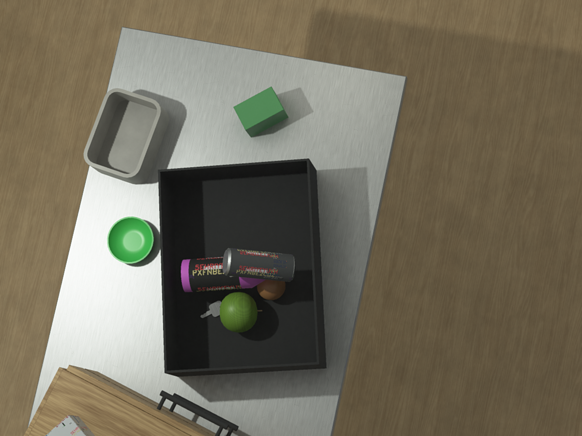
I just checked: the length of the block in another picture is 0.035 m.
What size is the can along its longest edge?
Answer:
0.14 m
